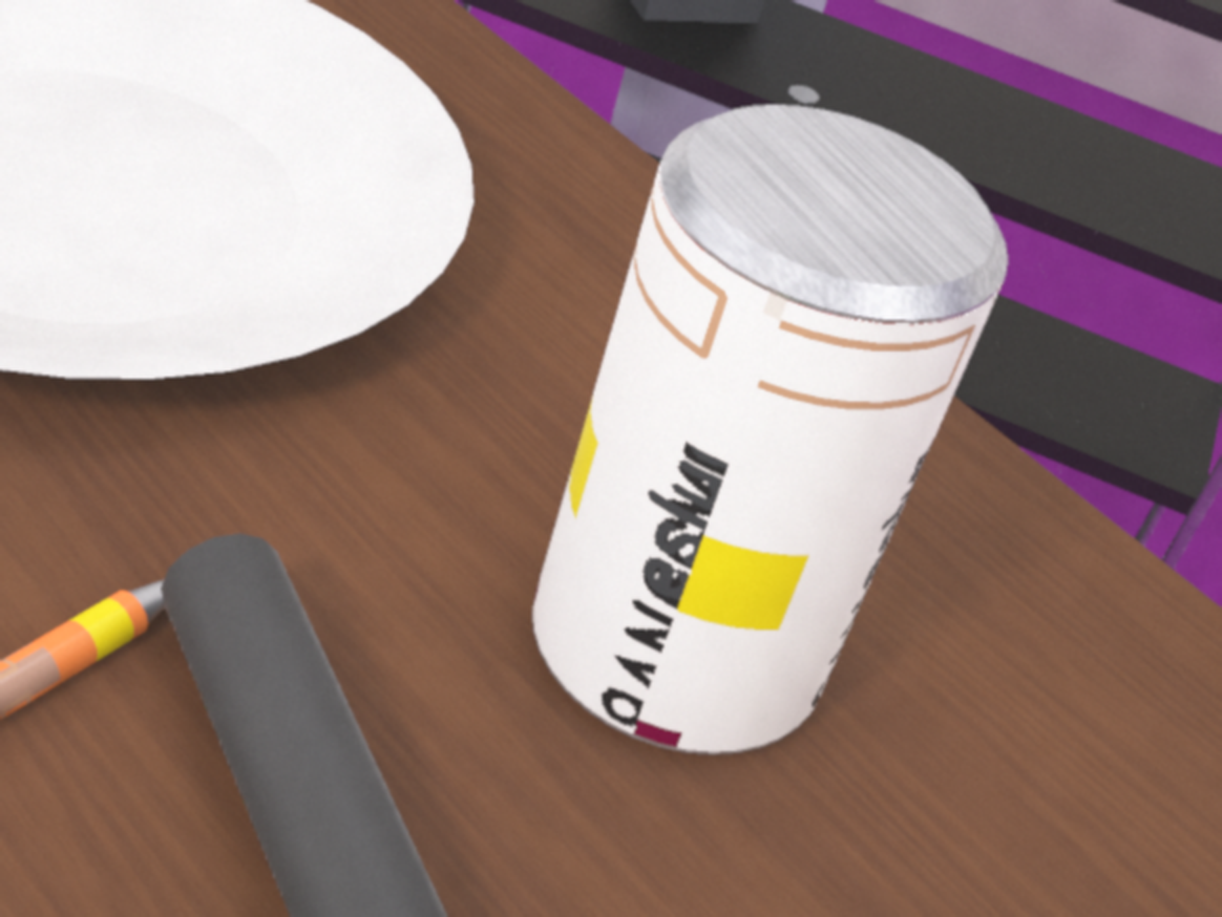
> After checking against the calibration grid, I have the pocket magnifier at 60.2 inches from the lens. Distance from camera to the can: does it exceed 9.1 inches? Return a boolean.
true
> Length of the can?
roughly 5.2 inches
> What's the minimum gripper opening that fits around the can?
roughly 2.5 inches
